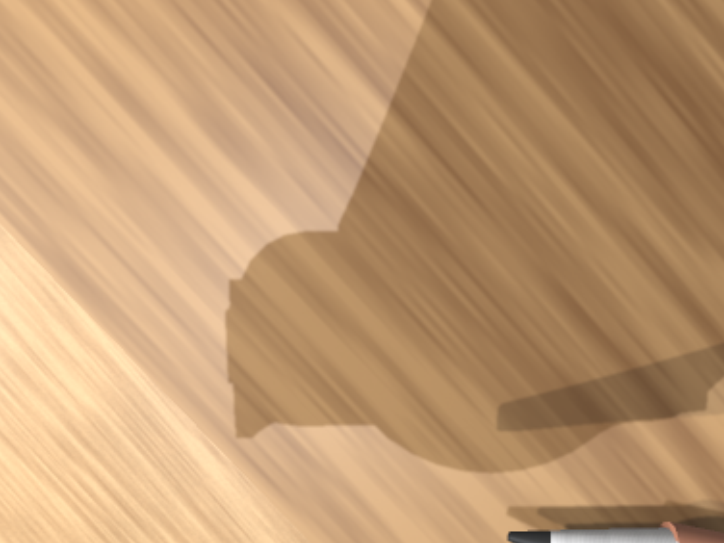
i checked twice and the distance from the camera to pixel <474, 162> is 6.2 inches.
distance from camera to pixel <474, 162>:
6.2 inches
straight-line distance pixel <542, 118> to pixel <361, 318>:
1.8 inches
